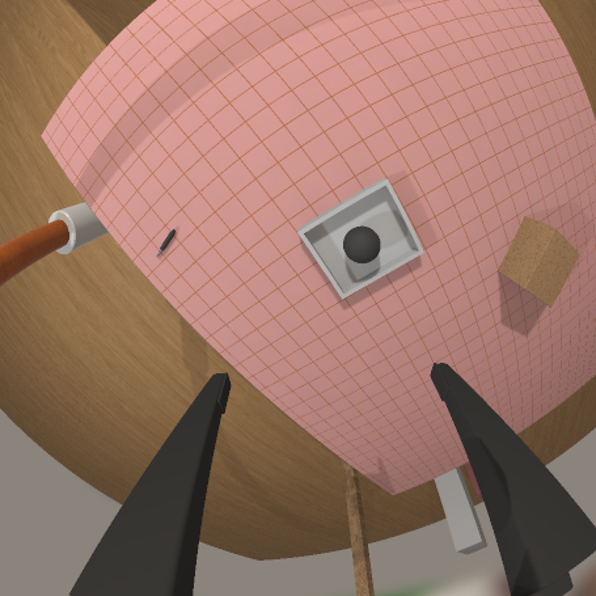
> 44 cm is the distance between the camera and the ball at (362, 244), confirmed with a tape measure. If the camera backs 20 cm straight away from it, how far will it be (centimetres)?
64 cm
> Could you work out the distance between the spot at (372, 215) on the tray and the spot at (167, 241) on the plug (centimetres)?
38.8 cm
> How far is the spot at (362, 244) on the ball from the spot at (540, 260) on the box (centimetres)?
36.6 cm
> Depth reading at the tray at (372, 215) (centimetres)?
48 cm
